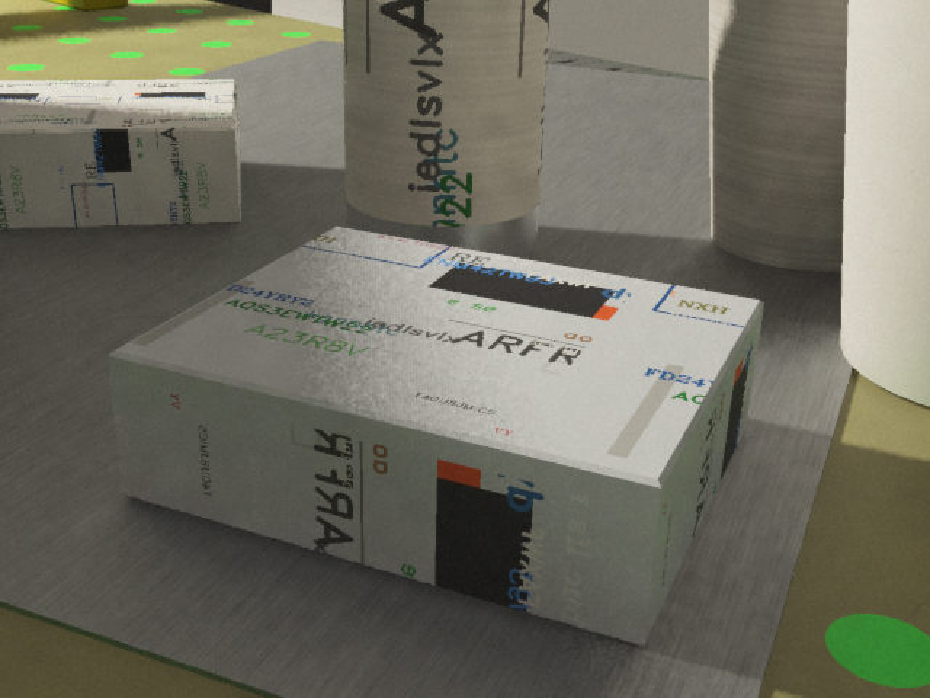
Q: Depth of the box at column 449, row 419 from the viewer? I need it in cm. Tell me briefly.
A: It's 16.9 cm away.
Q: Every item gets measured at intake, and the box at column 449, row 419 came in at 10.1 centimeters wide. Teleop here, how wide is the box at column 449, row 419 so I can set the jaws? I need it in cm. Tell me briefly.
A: 10.1 cm
